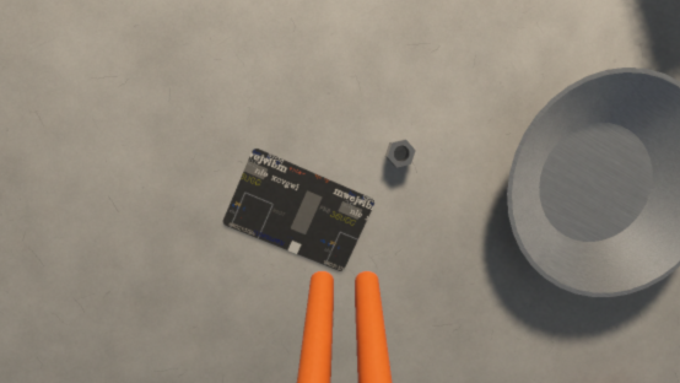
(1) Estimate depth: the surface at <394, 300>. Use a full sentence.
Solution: In camera coordinates, the surface at <394, 300> has a depth of 25.4 cm.
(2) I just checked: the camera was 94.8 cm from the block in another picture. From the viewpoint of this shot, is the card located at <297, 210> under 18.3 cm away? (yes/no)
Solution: no
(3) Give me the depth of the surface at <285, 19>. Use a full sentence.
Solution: The range from the camera to the surface at <285, 19> is 21.9 cm.
